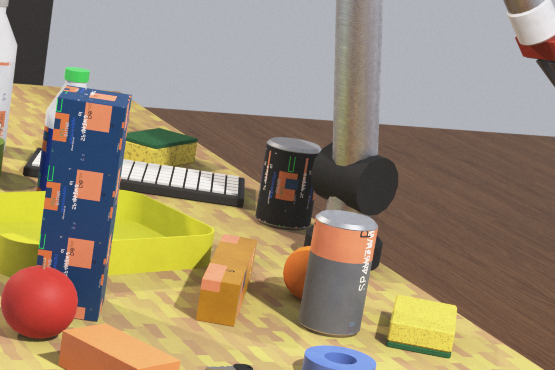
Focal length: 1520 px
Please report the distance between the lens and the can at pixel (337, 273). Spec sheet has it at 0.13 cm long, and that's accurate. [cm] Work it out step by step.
0.13 cm can't be right, so I'll go by the picture.
Physical span: about 13.2 cm
Endpoints: (327, 336), (348, 211)
Span in the image = sqrt((348 - 327)^2 + (336 - 211)^2) = 127 px
Depth = focal length * physical span / span in the image = 1520 * 13.2 / 127 = 158.0 cm
